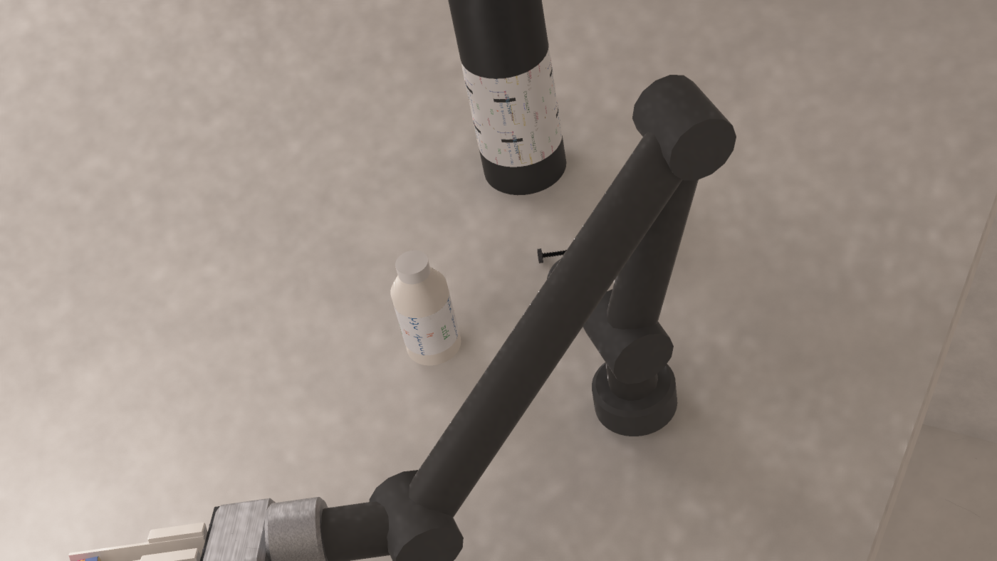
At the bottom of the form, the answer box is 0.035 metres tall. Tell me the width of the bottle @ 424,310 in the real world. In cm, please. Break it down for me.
Depth ≈ 135.9 cm
Edges: (397, 314), (451, 300)
Size in pixels = √((451 - 397)² + (314 - 300)²) = 56 px
Focal length ≈ 1490 px
True size = depth × size in pixels / focal length = 135.9 × 56 / 1490 = 5.1 cm
